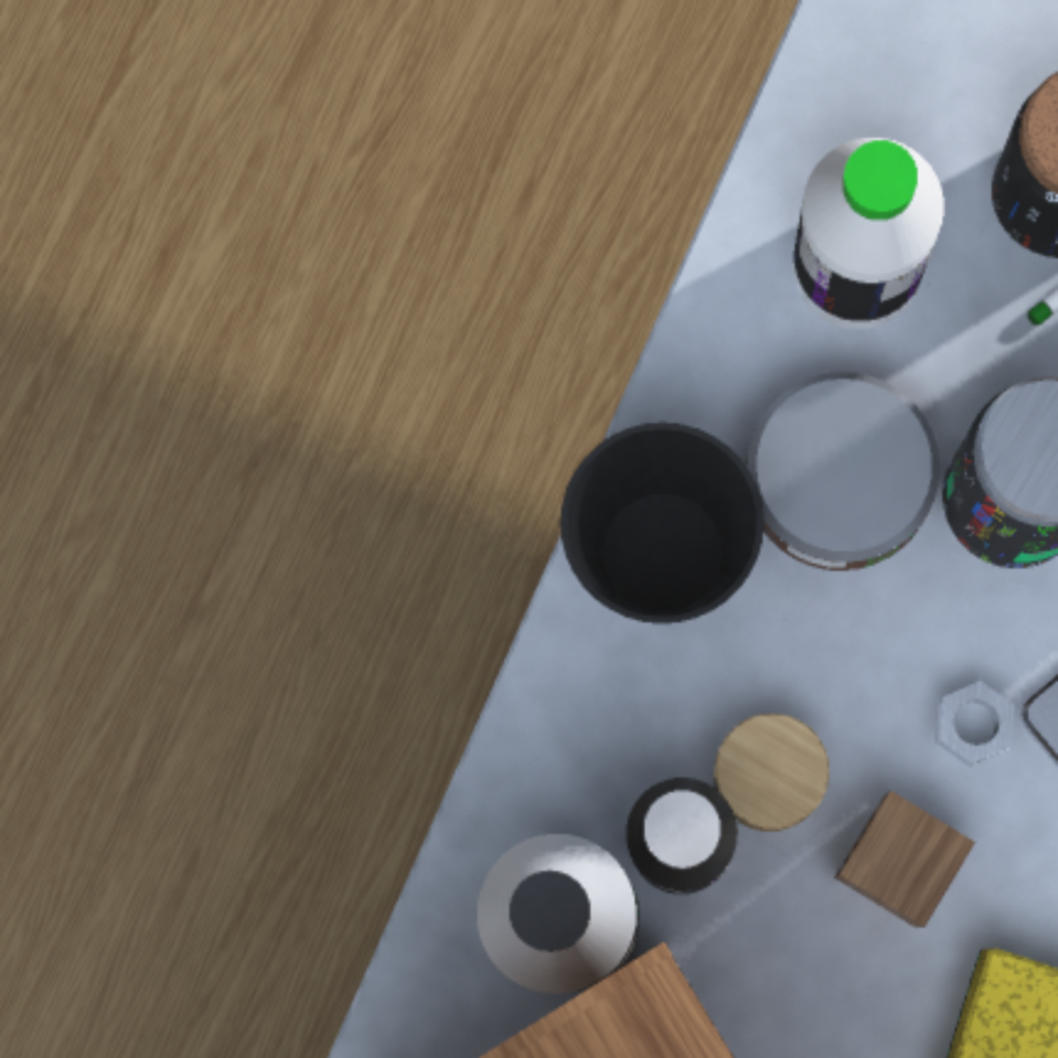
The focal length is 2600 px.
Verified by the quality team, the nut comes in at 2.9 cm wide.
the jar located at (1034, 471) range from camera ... 82.7 cm
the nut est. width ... 2.9 cm
